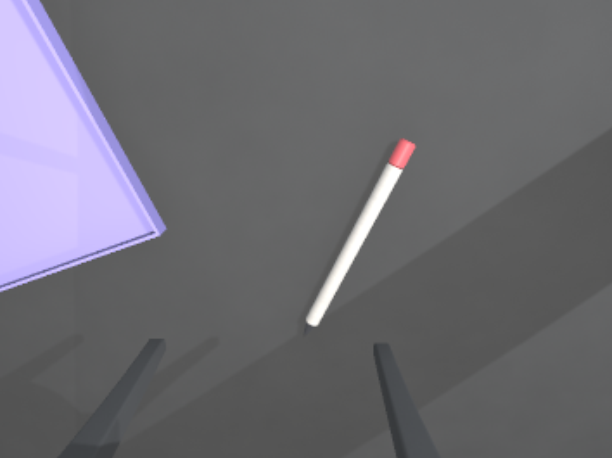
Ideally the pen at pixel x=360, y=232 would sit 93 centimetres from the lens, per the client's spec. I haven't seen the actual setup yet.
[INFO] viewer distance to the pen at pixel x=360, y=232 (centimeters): 21.1
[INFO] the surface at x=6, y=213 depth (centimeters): 21.4
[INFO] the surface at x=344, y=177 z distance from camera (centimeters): 20.8
